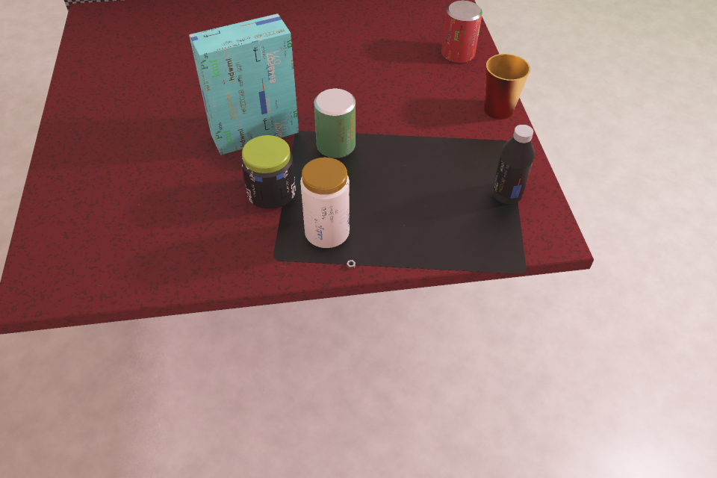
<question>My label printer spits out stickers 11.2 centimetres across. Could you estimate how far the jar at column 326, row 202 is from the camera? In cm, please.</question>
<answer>99.8 centimetres</answer>
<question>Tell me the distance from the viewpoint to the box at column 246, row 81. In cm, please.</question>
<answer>113.3 centimetres</answer>
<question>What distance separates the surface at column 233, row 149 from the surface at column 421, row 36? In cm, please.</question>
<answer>53.6 centimetres</answer>
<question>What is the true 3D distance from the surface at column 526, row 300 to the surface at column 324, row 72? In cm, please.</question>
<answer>101 centimetres</answer>
